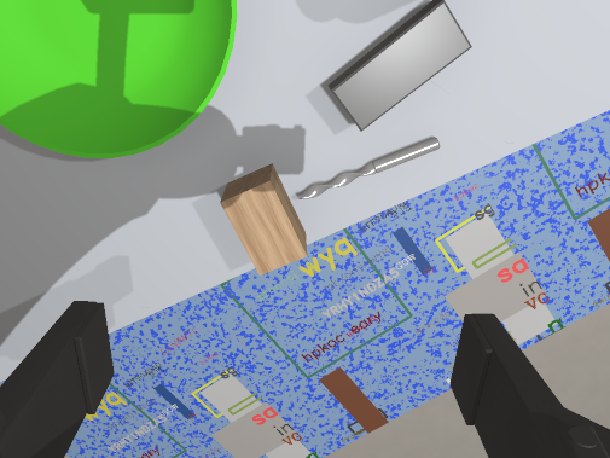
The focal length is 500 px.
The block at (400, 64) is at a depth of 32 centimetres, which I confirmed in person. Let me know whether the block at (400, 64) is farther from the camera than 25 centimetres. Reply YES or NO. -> YES.
